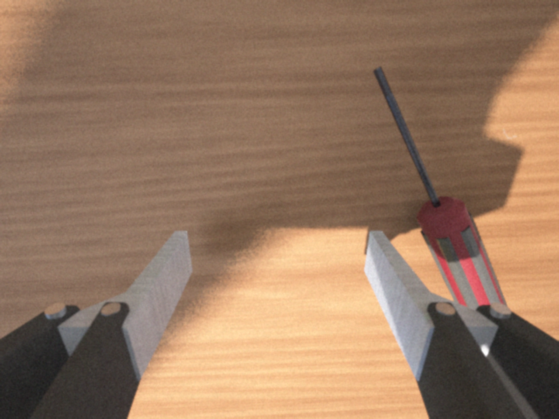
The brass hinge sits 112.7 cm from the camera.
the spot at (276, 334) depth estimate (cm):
16.2
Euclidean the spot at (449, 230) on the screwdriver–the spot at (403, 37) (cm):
7.6
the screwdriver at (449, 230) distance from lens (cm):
11.6
